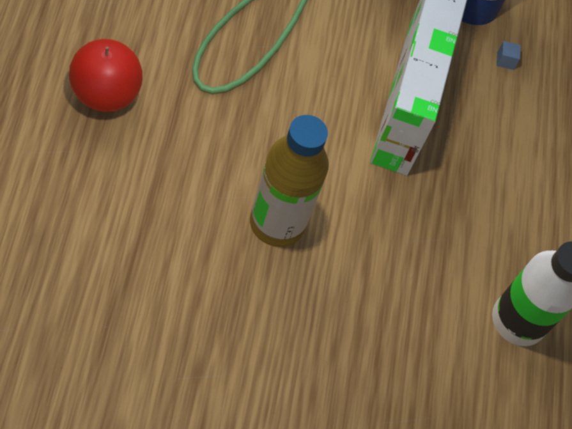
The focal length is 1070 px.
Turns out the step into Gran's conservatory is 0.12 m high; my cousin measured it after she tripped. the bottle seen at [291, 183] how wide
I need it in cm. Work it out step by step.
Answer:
Distance ≈ 85.8 cm
Endpoints: (263, 171), (320, 190)
Size in pixels = √((320 - 263)² + (190 - 171)²) = 60 px
Real size = distance × size in pixels / focal length = 85.8 × 60 / 1070 = 4.8 cm
